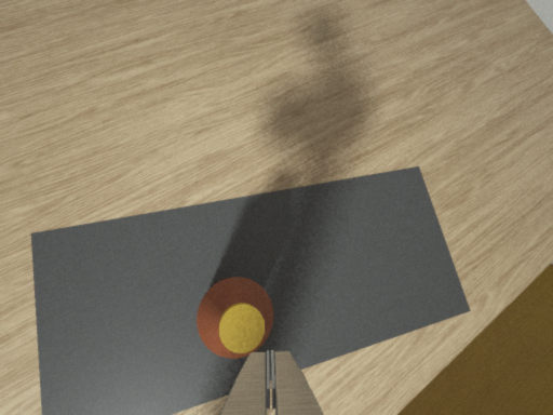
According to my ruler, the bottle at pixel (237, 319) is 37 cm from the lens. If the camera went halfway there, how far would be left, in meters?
0.185 m
